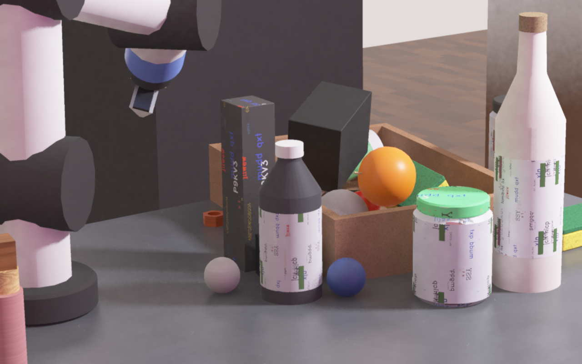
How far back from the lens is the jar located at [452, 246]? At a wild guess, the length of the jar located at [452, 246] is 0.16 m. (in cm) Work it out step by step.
True size ≈ 13.2 cm
Edges: (452, 186), (452, 306)
Size in pixels = 306 - 186 = 120 px
Focal length ≈ 1670 px
Depth = focal length · true size / size in pixels = 1670 · 13.2 / 120 = 183.7 cm
